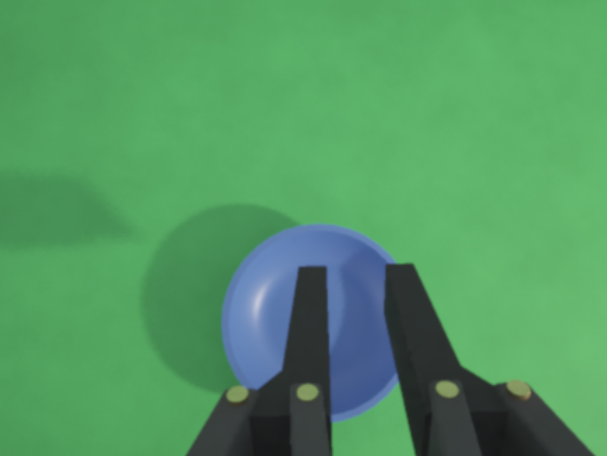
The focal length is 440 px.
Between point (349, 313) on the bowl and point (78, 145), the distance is 14.9 centimetres.
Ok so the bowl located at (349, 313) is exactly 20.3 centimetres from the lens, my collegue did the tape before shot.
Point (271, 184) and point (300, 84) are 5.5 centimetres apart.
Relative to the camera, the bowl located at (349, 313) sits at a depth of 20.3 centimetres.
